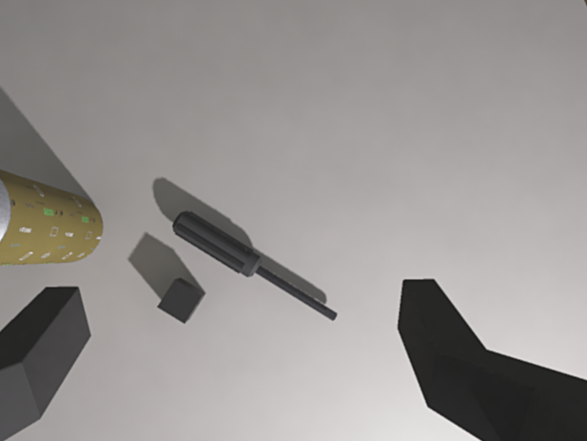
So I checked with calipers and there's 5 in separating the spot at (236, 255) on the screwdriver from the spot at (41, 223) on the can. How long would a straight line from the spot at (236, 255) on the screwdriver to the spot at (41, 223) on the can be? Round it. 5 in
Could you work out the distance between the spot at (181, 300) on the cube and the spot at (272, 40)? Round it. ~9 in
